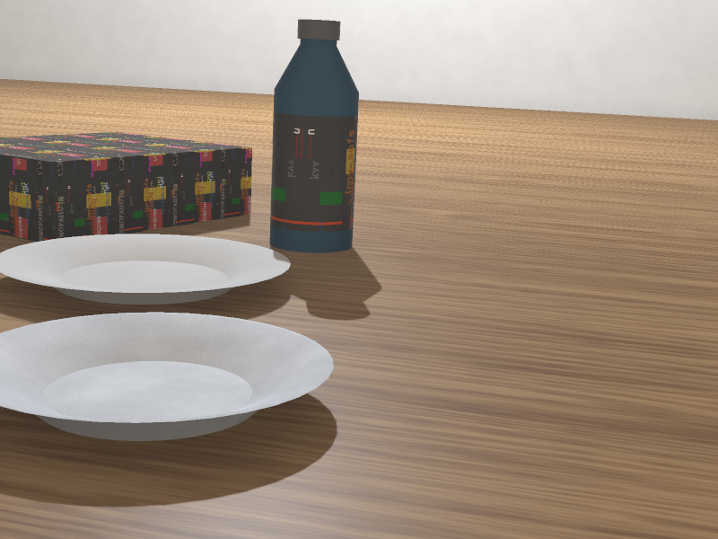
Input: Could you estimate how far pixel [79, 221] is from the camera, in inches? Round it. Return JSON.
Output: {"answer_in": 29}
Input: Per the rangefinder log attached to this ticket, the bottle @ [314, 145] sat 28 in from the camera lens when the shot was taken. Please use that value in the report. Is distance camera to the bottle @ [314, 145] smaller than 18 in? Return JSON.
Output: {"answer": false}
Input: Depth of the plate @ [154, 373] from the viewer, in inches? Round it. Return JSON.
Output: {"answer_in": 17}
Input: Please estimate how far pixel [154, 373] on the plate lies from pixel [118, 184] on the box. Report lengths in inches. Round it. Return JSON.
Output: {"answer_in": 14}
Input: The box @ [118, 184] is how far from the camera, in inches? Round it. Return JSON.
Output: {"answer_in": 30}
